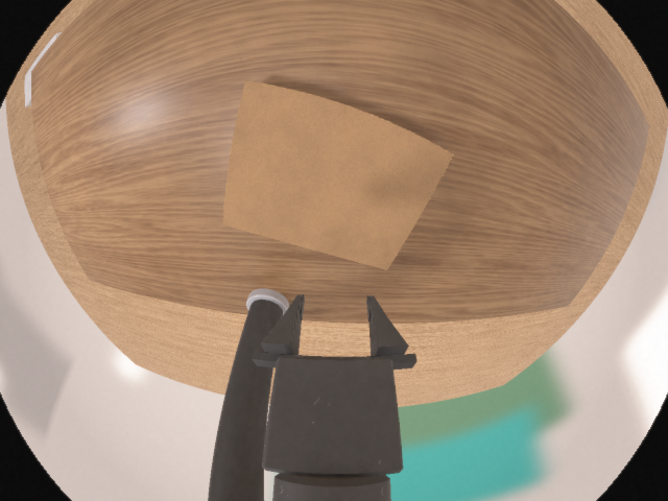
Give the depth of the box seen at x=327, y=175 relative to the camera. 0.245 m.
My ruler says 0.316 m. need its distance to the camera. 0.316 m.
